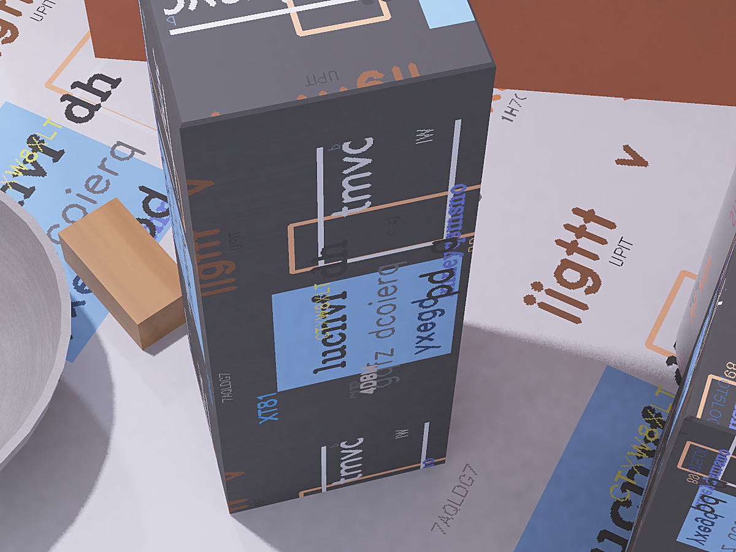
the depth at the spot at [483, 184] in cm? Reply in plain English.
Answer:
Approximately 56.4 cm.
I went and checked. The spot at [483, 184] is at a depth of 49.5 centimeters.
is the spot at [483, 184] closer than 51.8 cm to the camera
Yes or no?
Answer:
Yes
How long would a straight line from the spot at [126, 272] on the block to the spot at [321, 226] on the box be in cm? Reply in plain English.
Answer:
It comes to 14.2 cm.
